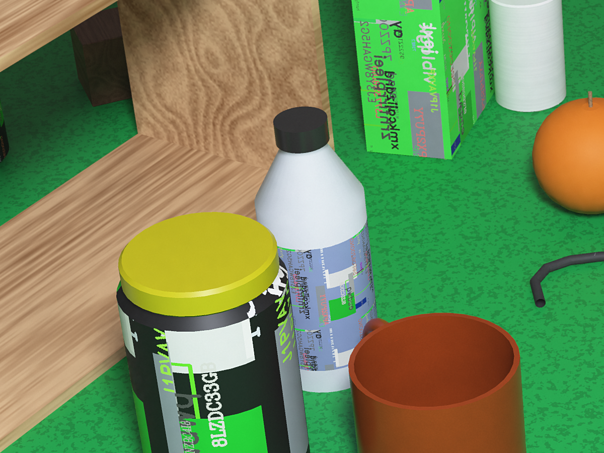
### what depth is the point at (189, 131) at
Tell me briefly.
Roughly 1.561 metres from the viewpoint.

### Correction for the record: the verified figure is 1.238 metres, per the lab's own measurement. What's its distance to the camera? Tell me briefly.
1.238 metres.

